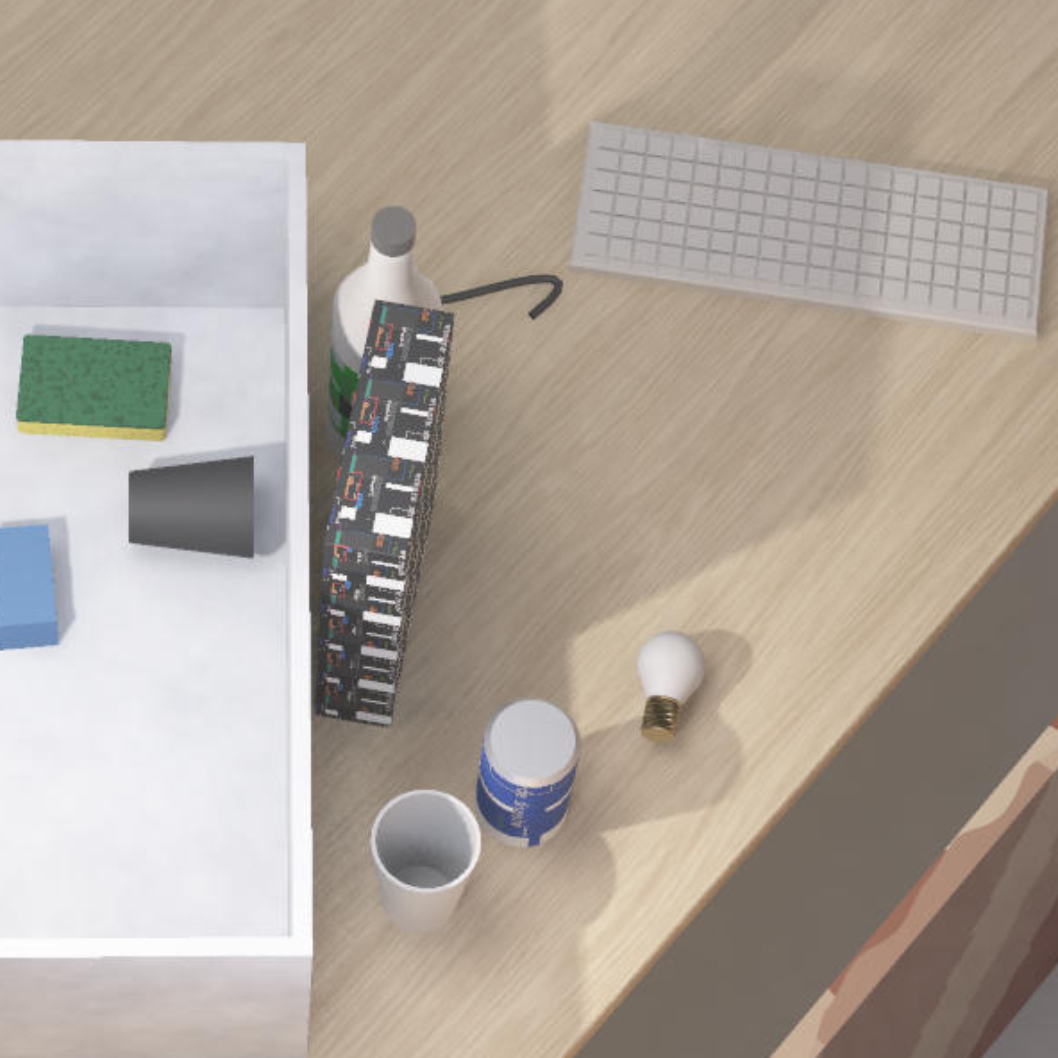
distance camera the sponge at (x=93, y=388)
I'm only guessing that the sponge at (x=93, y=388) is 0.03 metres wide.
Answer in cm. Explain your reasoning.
Real span ≈ 7.5 cm
Opposite edges: (91, 437), (96, 339)
Span in pixels = √((96 - 91)² + (437 - 339)²) = 98 px
Focal length ≈ 3860 px
Distance from the camera = focal length × real span / span in pixels = 3860 × 7.5 / 98 = 295.4 cm
